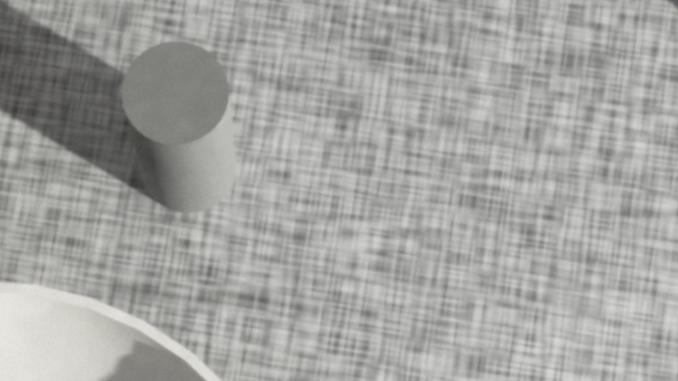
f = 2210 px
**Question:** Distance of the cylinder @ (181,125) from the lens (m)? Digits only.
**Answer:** 0.626

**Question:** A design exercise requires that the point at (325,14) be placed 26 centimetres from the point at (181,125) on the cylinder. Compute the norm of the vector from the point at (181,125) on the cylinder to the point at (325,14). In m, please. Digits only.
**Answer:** 0.114

